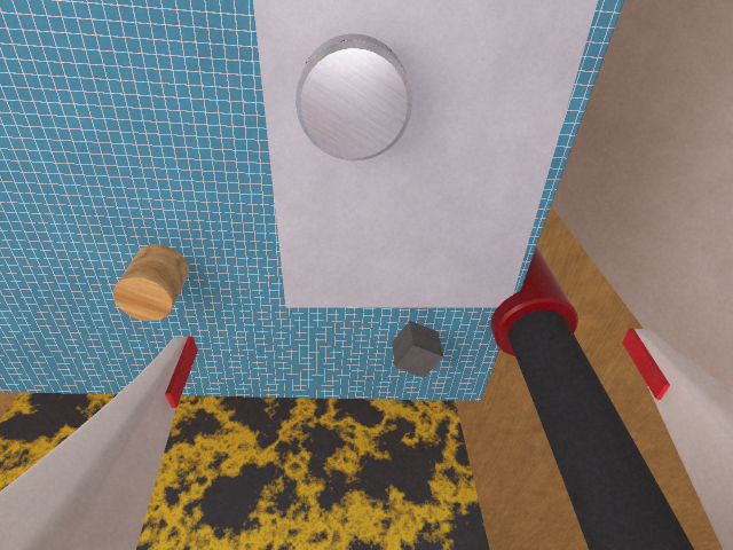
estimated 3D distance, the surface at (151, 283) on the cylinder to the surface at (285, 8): 9.7in
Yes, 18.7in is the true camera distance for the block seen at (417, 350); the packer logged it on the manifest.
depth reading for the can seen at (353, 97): 12.6in
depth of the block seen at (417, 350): 18.7in
